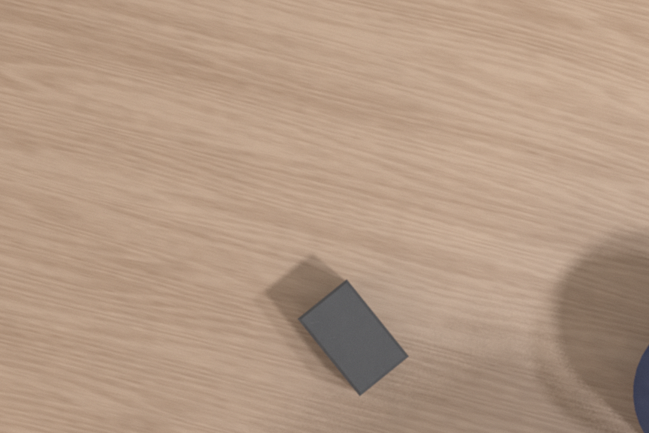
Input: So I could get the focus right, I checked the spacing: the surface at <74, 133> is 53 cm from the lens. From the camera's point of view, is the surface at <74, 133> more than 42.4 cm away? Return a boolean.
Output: True
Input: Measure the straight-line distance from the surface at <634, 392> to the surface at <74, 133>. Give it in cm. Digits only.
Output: 24.2
